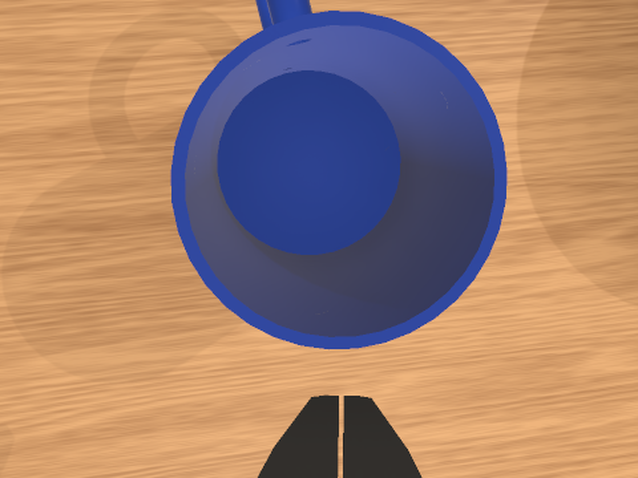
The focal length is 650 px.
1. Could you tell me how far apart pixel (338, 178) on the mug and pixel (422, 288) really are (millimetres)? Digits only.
92
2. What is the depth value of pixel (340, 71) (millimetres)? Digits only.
226
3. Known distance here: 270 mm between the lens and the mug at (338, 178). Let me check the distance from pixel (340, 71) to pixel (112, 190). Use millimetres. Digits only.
105
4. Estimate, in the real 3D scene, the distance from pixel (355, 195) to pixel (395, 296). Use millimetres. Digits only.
93
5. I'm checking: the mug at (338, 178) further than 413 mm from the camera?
no
